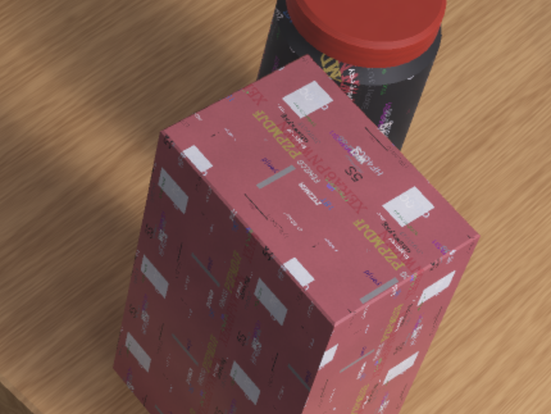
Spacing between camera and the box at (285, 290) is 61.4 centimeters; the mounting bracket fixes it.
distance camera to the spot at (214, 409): 70 centimeters
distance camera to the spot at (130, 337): 73.2 centimeters
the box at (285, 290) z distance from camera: 61.4 centimeters
